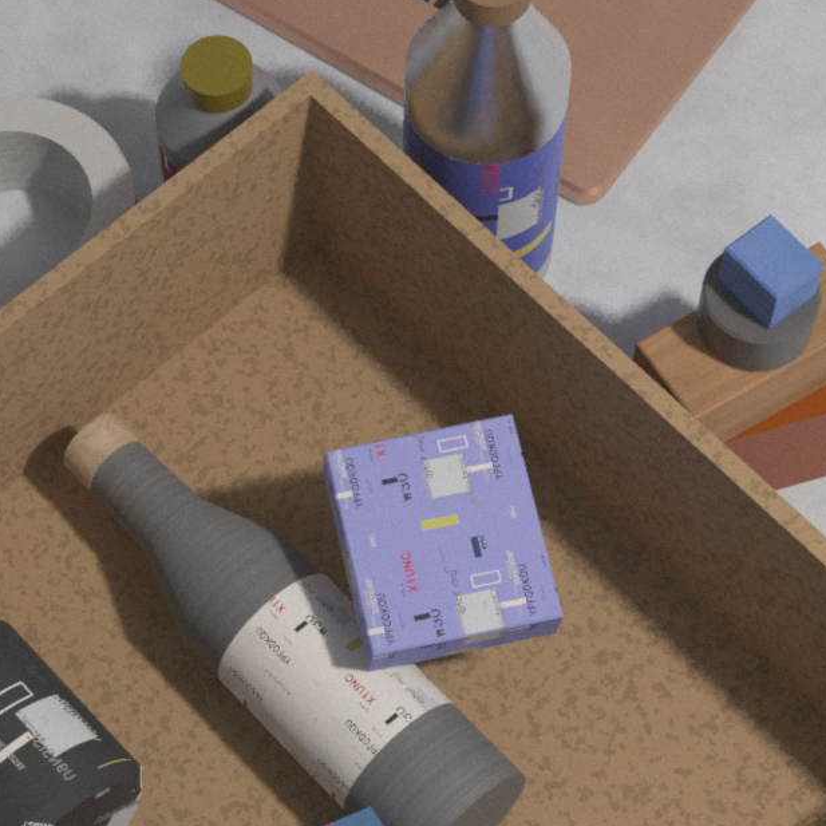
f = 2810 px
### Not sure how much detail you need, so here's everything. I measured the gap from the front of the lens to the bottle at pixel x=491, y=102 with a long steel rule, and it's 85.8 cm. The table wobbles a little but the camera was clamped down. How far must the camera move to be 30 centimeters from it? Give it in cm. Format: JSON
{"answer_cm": 55.8}

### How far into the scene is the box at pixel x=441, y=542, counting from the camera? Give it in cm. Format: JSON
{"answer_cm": 84.6}

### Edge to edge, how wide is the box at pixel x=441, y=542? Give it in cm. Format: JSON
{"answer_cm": 6}

